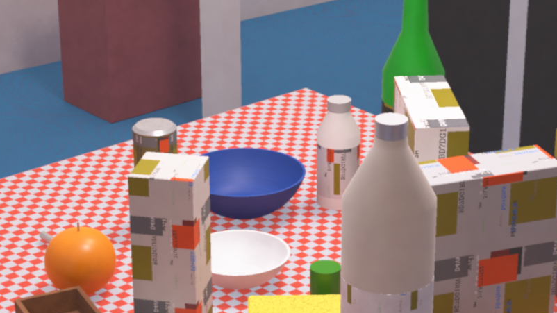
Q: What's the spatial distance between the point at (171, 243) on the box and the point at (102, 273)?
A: Straight line: 0.17 m.
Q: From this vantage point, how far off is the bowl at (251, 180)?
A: About 2.05 m.
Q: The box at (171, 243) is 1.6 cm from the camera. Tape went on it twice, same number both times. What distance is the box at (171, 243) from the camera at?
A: 1.6 cm can't be right. It looks like about 1.62 m.
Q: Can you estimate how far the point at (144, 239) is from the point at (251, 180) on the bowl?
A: Roughly 0.44 m in a straight line.
